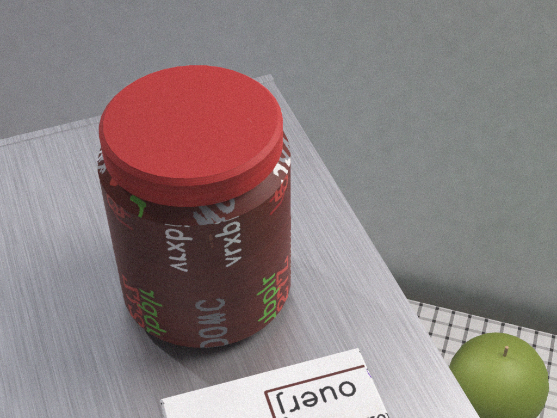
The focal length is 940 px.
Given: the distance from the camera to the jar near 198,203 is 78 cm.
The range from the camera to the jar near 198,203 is 78 cm.
